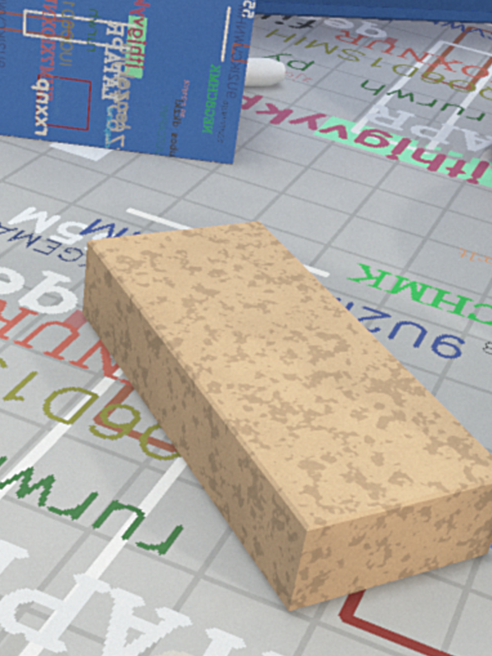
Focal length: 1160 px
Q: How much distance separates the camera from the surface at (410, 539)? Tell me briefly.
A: Along the camera's viewing axis, the surface at (410, 539) is 0.264 m out.
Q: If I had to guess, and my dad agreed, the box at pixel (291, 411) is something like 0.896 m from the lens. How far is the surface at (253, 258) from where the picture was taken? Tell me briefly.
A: Seen from the camera, the surface at (253, 258) lies at a depth of 0.34 m.
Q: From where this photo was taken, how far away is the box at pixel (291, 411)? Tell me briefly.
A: The distance from the camera to the box at pixel (291, 411) is 0.278 m.
